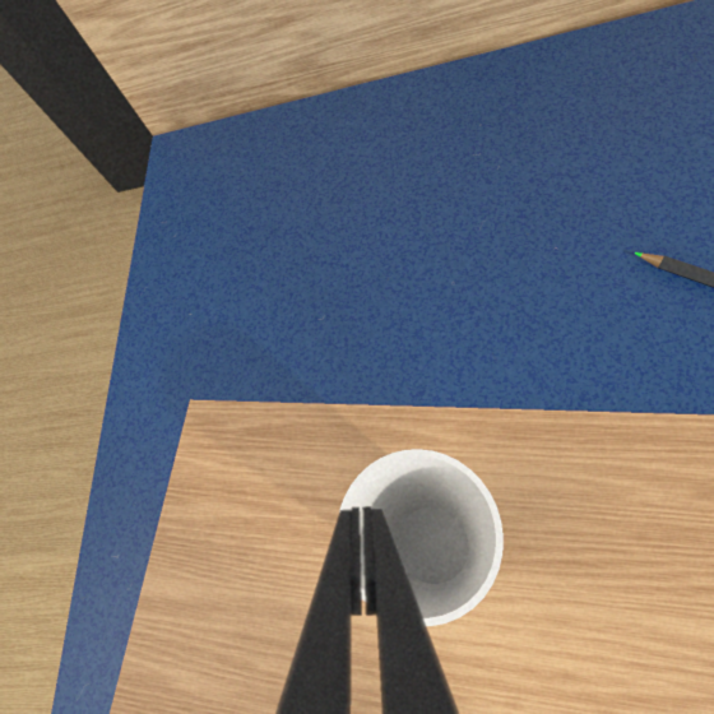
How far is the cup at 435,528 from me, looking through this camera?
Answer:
roughly 31.3 cm
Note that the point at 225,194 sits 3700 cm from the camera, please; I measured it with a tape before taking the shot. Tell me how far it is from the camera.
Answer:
About 49.9 cm, going by the photo. Is 3700 cm a typo?
